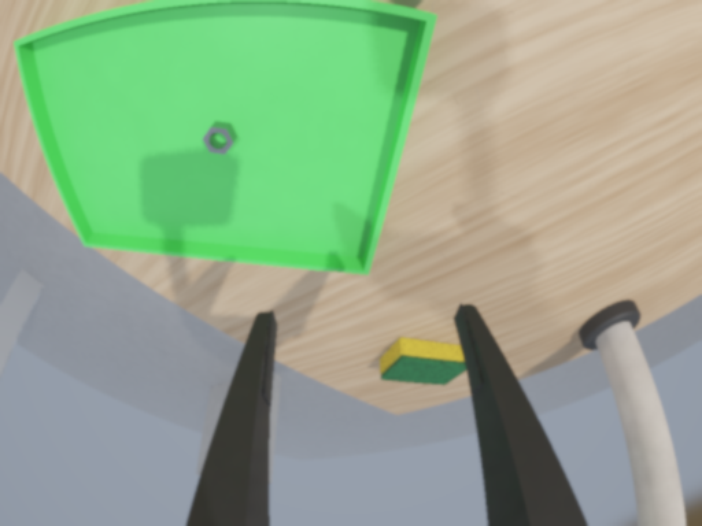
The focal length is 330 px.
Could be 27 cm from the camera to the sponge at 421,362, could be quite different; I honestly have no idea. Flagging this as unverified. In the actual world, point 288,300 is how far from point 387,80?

20 cm

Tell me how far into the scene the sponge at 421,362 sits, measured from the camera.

32 cm

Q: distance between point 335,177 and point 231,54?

9 cm

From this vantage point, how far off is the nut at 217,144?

17 cm

